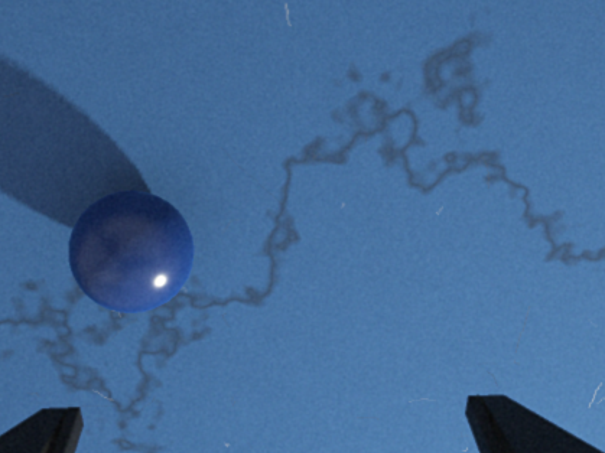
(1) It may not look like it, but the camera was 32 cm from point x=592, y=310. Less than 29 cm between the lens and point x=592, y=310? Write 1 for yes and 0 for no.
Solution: 0
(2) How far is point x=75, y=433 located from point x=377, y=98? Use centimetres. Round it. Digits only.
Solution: 18
